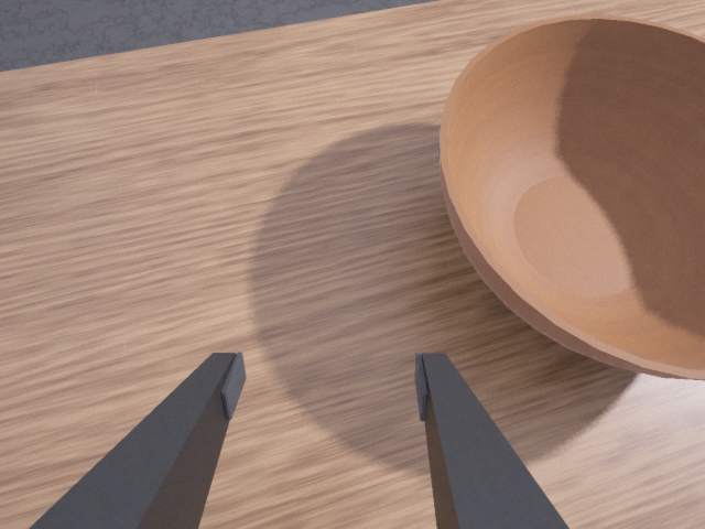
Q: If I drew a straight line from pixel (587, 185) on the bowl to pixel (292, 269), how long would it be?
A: Approximately 17.2 cm
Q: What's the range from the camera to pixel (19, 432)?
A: Approximately 19.8 cm
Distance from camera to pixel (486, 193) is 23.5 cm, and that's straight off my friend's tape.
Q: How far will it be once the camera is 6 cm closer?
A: 17.5 cm
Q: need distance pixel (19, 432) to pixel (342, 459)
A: Approximately 13.1 cm
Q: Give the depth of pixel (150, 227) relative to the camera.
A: Approximately 22.9 cm
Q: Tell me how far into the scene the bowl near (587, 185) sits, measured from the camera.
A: Approximately 24.8 cm
